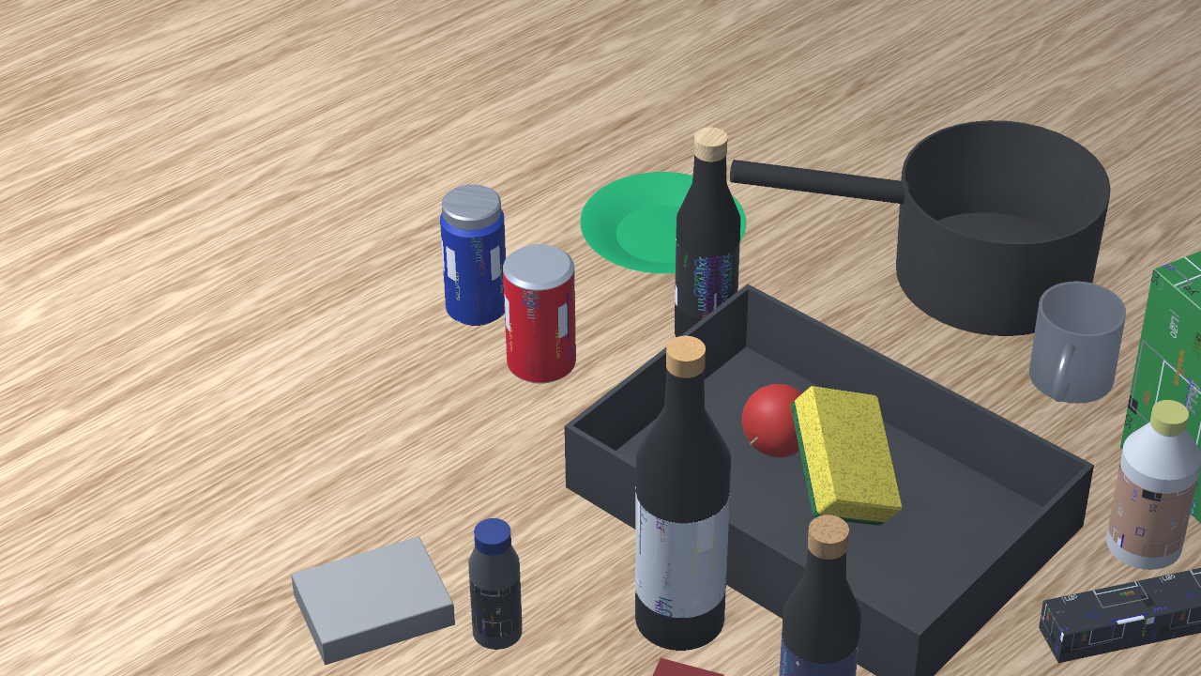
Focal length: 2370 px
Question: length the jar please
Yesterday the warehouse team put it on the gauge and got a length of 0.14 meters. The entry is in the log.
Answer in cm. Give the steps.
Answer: Physical span ~ 14.0 cm (your figure)
Answer: 14.0 cm
